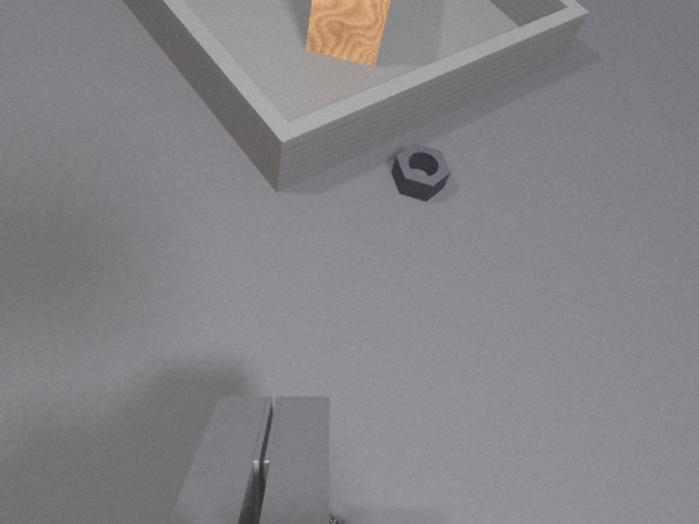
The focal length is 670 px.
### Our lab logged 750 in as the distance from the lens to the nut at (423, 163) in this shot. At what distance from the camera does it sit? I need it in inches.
About 8.9 in, going by the photo. Is 750 in a typo?

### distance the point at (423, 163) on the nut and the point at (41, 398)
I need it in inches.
around 5.3 in

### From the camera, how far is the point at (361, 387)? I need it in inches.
around 7.2 in

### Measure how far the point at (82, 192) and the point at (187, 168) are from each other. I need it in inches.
around 1.3 in

